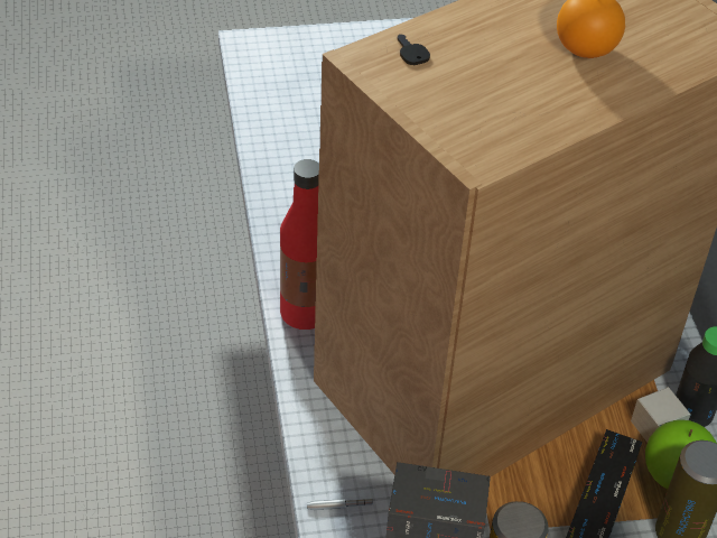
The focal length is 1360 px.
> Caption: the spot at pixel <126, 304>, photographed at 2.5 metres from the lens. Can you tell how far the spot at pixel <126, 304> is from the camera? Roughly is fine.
2.5 metres
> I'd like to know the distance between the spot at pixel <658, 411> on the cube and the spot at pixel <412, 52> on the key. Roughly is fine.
Roughly 0.5 metres
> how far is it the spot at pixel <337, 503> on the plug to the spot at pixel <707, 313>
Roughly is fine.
Roughly 0.9 metres
